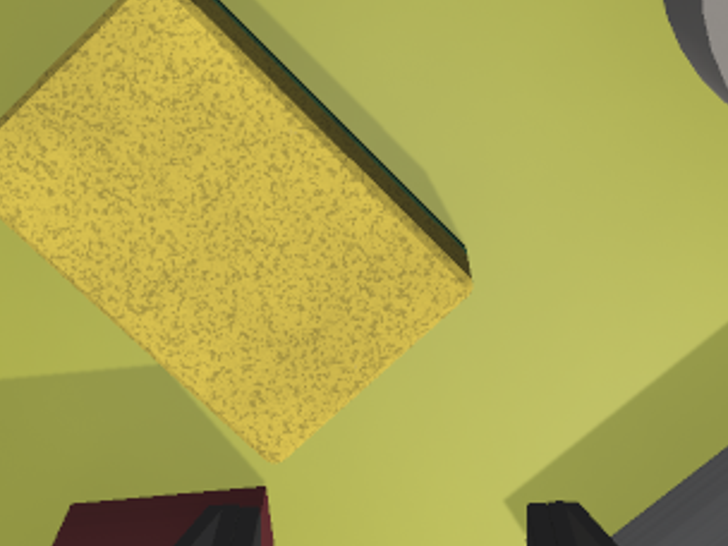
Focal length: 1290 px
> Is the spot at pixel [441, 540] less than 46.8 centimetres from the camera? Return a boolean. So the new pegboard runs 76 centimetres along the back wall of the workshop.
true
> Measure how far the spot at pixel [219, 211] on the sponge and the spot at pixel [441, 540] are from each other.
12.9 centimetres
